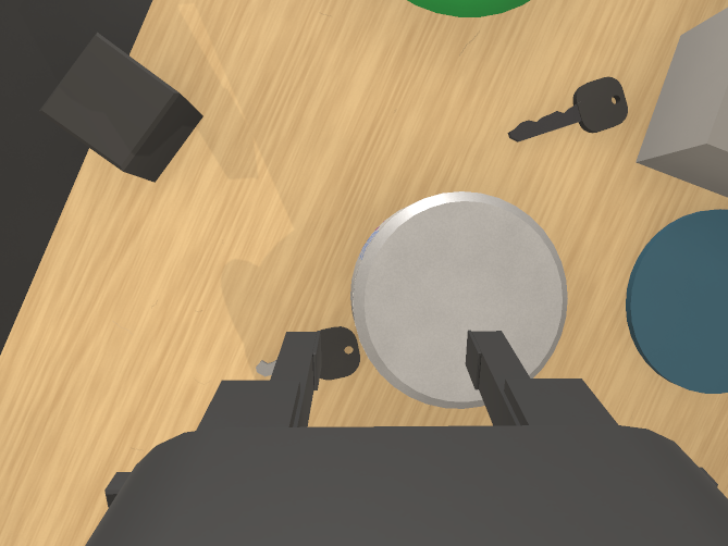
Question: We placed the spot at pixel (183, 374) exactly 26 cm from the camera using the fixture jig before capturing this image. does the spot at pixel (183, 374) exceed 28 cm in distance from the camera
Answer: no

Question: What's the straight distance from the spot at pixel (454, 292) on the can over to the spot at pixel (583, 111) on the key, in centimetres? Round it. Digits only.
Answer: 13

